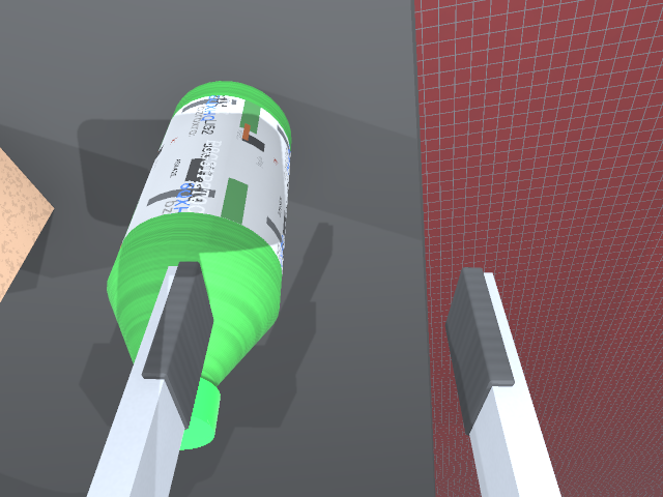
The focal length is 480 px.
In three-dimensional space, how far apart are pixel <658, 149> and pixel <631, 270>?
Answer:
19.3 inches
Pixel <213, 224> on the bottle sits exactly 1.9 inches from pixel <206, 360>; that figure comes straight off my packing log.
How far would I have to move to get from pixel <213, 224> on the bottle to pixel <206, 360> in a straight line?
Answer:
1.9 inches
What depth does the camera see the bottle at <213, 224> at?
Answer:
6.9 inches
